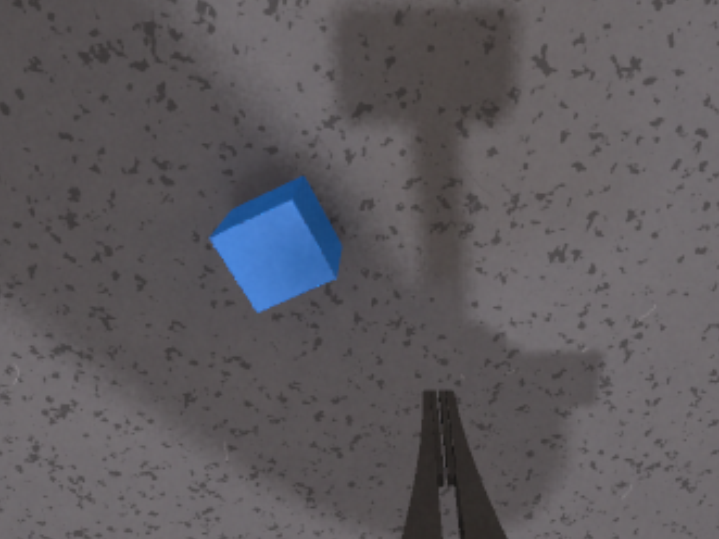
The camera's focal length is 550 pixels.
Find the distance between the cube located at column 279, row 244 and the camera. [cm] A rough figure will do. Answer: 18
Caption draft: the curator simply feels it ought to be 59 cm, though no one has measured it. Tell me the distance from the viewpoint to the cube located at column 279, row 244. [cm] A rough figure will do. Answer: 18
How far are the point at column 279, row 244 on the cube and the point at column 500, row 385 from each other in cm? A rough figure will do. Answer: 12
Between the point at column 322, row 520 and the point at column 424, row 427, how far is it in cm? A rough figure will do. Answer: 14
